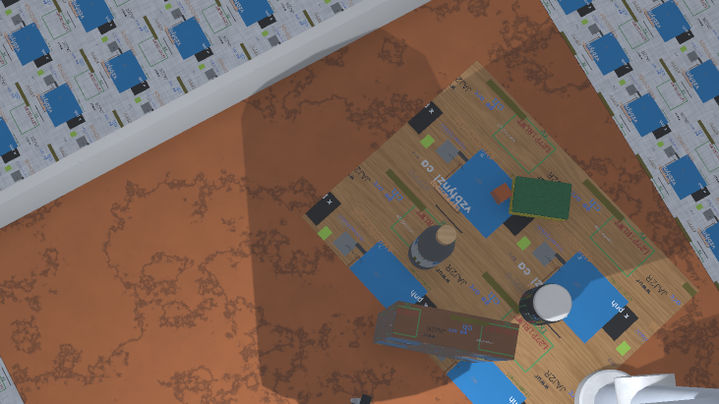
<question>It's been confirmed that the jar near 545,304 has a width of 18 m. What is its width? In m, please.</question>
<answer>That 18 m doesn't fit this picture. I'd estimate 0.06 m.</answer>
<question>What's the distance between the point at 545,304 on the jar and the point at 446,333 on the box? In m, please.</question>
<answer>0.28 m.</answer>
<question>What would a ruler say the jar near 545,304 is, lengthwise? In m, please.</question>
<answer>0.09 m.</answer>
